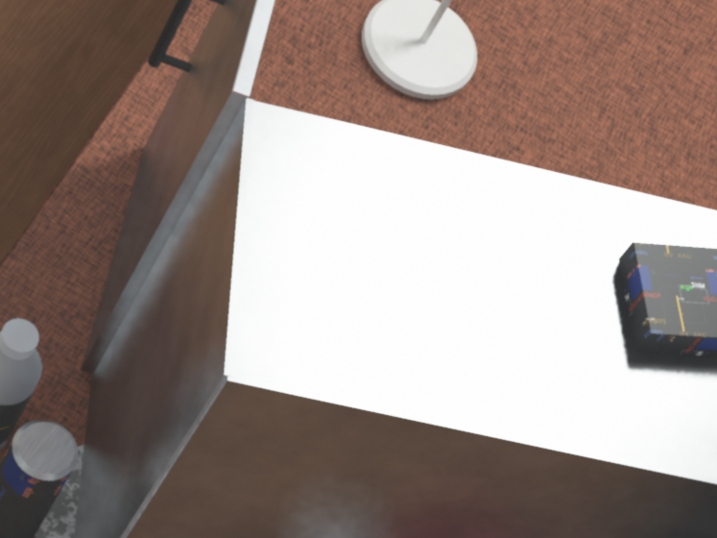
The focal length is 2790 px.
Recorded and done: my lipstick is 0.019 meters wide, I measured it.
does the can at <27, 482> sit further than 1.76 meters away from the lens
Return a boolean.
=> True
